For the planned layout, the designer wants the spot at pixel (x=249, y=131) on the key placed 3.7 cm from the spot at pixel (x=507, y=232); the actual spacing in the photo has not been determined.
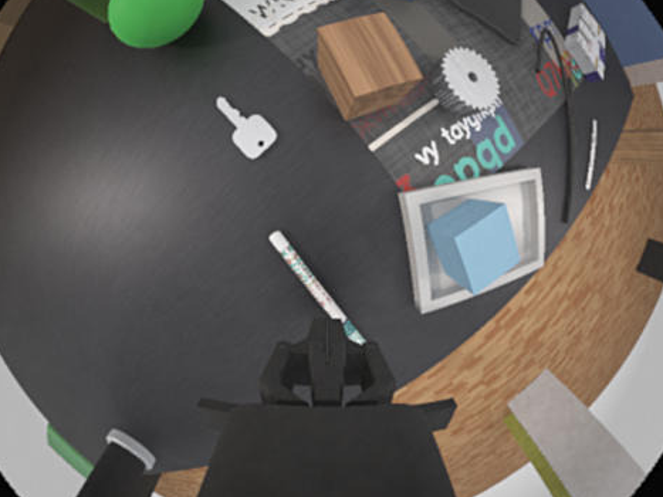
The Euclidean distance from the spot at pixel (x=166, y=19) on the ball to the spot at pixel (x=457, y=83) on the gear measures 17.4 cm.
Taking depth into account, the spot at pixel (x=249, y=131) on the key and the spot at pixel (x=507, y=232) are 15.7 cm apart.
